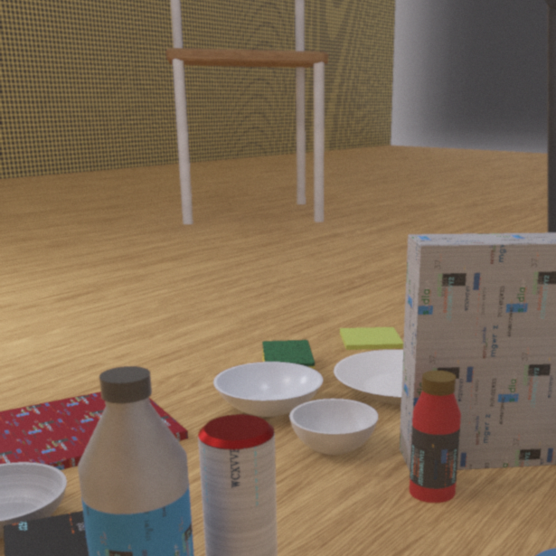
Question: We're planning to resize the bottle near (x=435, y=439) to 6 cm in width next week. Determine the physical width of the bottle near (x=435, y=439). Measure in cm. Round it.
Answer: roughly 4 cm

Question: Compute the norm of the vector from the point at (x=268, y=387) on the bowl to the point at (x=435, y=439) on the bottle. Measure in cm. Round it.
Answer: roughly 32 cm

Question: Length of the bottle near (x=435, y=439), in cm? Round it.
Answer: roughly 12 cm

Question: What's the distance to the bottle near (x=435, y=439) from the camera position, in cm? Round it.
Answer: roughly 68 cm

